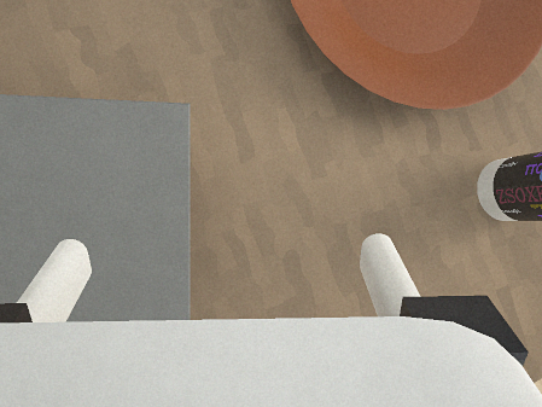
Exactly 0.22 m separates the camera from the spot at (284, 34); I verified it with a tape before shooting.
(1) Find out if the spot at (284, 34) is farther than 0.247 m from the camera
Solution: no
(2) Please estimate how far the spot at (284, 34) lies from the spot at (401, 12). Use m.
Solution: Between the spot at (284, 34) and the spot at (401, 12), the distance is 0.065 m.
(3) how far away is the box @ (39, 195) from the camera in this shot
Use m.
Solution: The box @ (39, 195) has a depth from the camera of 0.14 m.
